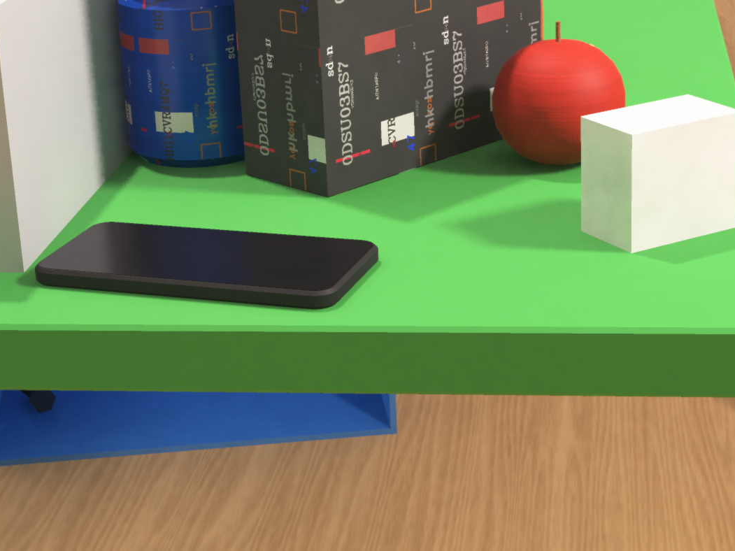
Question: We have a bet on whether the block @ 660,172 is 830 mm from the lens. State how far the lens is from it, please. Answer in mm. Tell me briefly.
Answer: 804 mm from the camera.

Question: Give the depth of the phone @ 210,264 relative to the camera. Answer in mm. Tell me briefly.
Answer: The camera is 795 mm from the phone @ 210,264.

